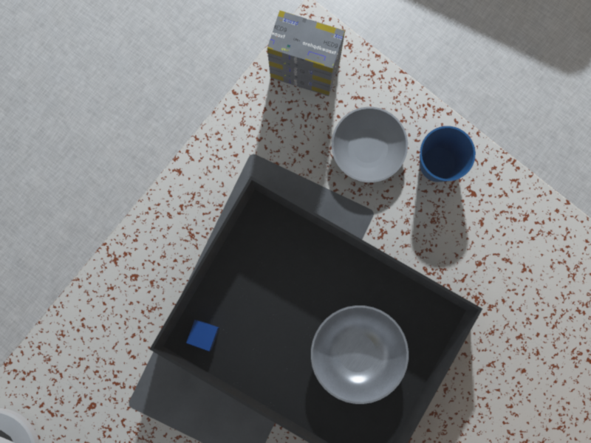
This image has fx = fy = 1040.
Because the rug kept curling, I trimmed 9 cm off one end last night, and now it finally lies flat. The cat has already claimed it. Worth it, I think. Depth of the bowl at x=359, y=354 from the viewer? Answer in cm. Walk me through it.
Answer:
Physical size ~ 15.0 cm
Edges: (311, 354), (408, 354)
Size in pixels = 408 - 311 = 97 px
Distance from the camera = focal length * physical size / size in pixels = 1040 * 15.0 / 97 = 160.8 cm
